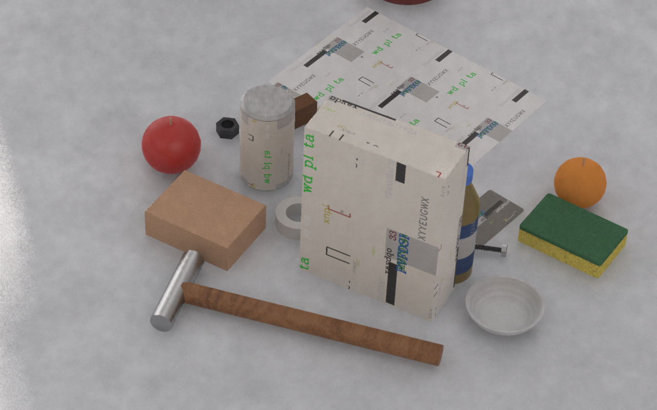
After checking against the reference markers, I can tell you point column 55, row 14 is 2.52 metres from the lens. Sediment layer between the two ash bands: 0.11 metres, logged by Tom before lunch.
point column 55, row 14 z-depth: 2.52 metres
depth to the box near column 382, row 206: 2.09 metres
